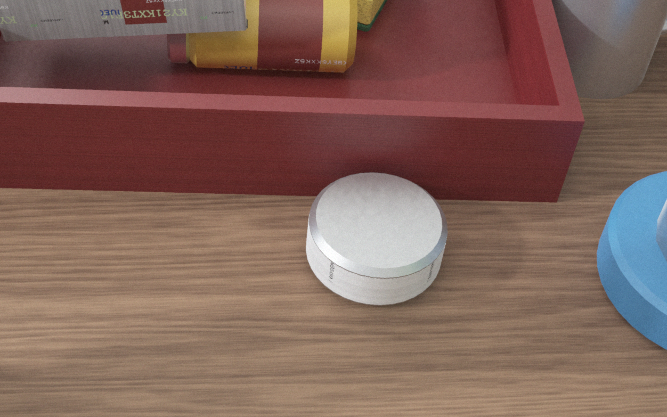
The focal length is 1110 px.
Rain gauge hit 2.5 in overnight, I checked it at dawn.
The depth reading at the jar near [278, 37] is 29.8 in.
